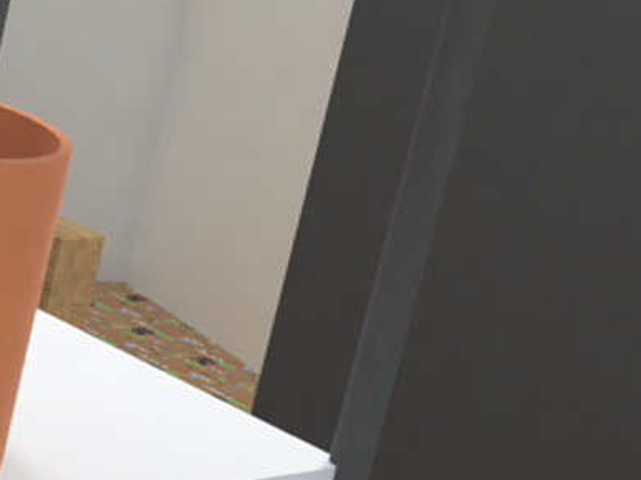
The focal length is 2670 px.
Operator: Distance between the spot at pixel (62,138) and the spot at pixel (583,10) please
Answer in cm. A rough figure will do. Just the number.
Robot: 92
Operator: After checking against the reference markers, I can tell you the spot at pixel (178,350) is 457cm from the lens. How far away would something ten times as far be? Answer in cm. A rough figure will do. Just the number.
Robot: 4570
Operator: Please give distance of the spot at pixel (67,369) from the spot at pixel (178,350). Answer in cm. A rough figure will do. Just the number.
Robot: 387
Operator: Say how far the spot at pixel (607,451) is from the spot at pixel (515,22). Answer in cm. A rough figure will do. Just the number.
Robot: 24
